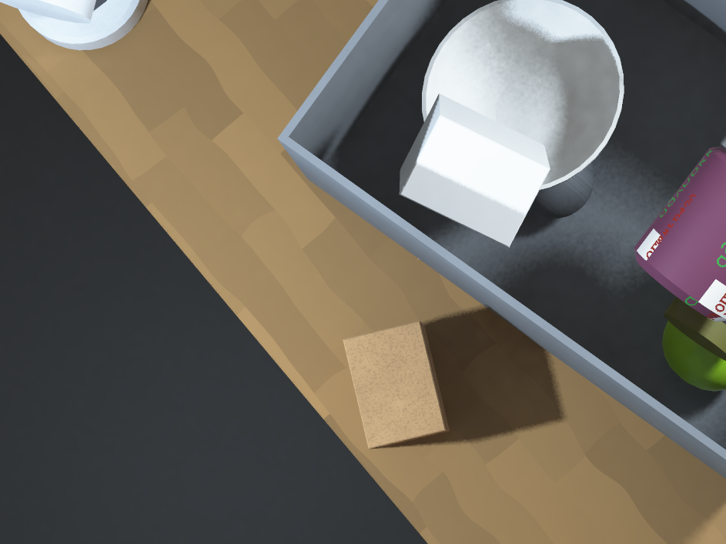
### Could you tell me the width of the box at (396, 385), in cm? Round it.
Approx. 6 cm

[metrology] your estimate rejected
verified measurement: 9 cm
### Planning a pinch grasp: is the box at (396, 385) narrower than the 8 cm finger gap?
Nope

